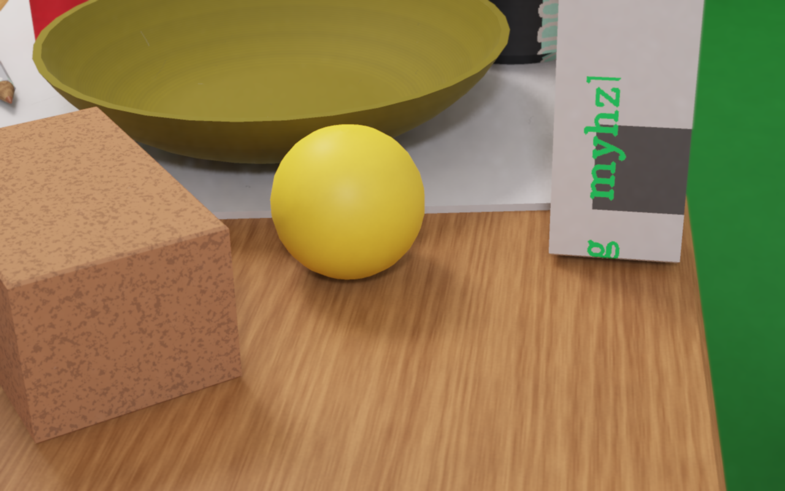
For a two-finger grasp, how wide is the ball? Approx. 4.3cm.
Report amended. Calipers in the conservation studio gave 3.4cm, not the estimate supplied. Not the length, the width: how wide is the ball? 3.4cm.
